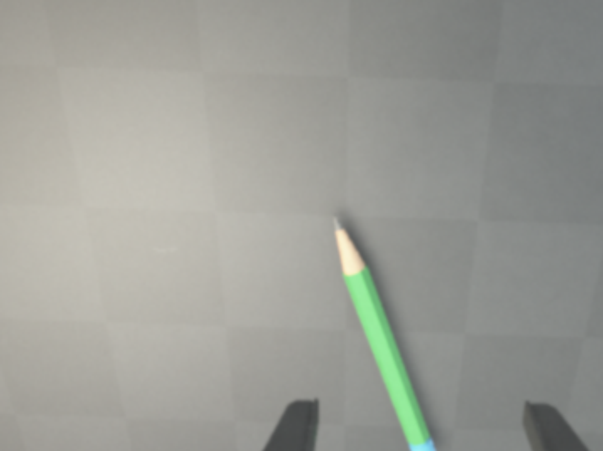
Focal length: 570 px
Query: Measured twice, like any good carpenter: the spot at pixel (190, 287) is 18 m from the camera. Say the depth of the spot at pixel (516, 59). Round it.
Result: About 15 cm
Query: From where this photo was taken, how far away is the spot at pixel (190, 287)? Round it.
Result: About 18 cm, going by the photo. Is 18 m a typo?
